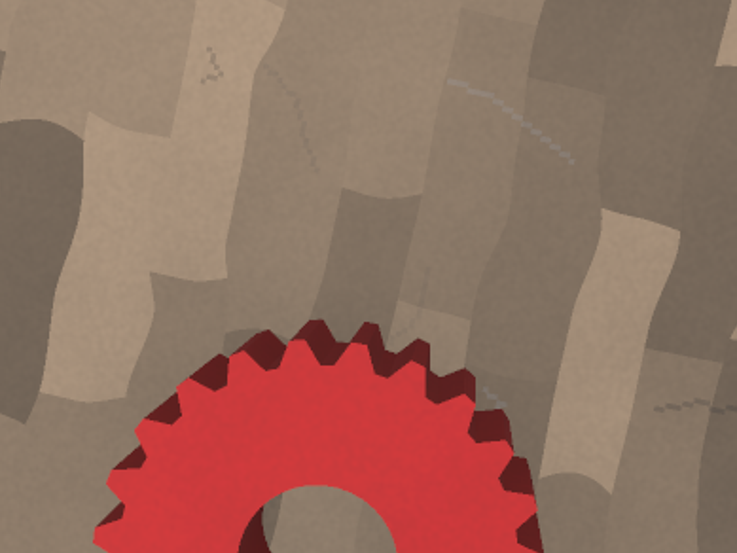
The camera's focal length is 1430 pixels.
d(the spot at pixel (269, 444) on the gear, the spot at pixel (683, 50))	59 millimeters.
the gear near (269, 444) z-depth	138 millimeters.
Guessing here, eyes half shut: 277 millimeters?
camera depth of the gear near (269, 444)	138 millimeters.
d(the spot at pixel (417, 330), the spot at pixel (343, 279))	10 millimeters.
